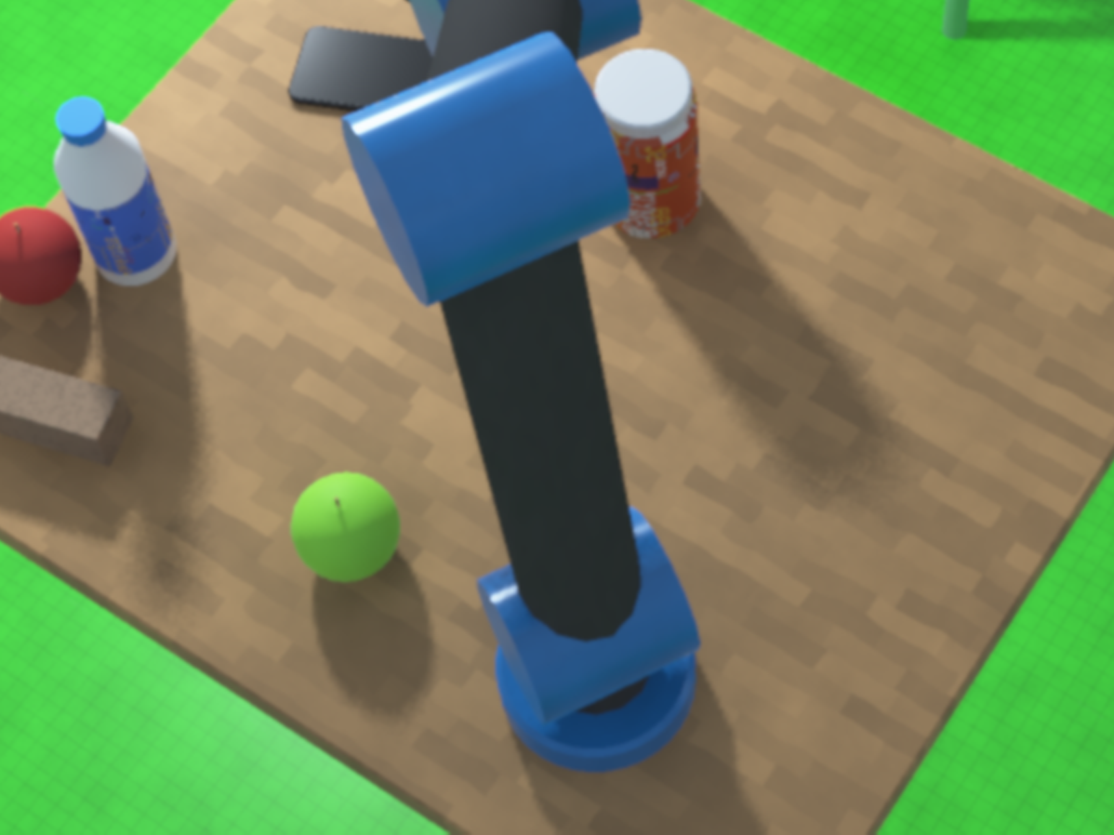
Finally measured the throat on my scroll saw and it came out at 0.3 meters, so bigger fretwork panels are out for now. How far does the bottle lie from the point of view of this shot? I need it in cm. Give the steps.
Real size ≈ 5.7 cm
Edge pixels: (70, 206), (151, 174)
Apparent size = √((151 − 70)² + (206 − 174)²) = 87 px
Focal length ≈ 2490 px
Depth = focal length × real size ÷ apparent size = 2490 × 5.7 ÷ 87 = 163.1 cm
